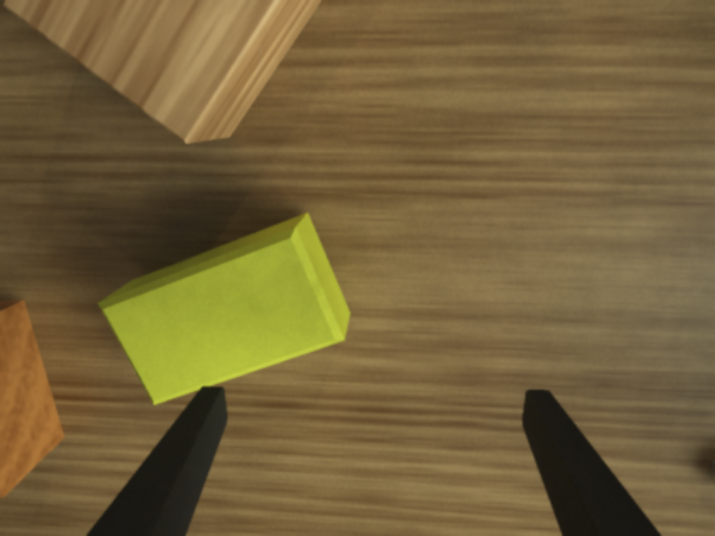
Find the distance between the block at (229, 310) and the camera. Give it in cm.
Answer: 11cm.
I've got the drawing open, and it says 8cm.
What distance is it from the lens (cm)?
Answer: 8cm.
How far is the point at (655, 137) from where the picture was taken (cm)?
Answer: 8cm.
